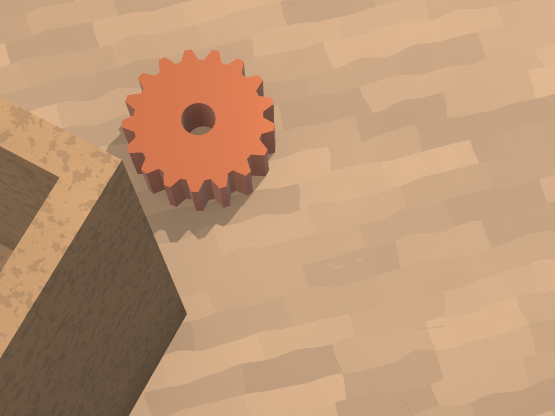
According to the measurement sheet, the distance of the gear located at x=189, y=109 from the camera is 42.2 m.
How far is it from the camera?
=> Roughly 42.2 centimetres. The 42.2 m figure must have the wrong number or unit.
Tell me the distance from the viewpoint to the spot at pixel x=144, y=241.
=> 31.2 centimetres
